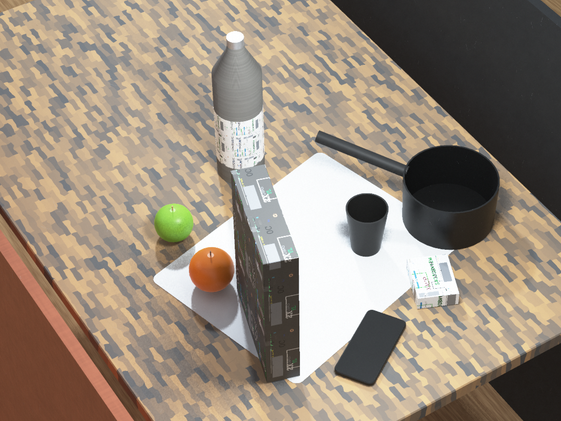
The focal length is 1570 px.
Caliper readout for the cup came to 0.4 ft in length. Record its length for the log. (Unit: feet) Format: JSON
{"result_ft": 0.4}
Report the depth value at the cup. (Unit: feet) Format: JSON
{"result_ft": 9.8}
